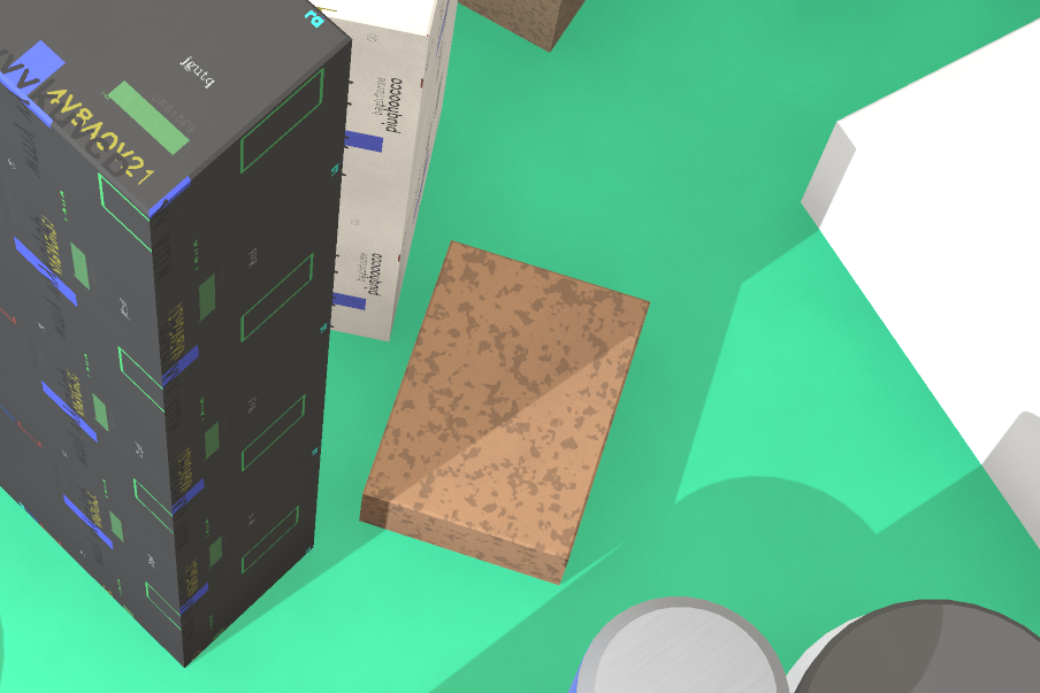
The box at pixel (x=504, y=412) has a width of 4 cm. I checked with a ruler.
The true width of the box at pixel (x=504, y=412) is 4 cm.
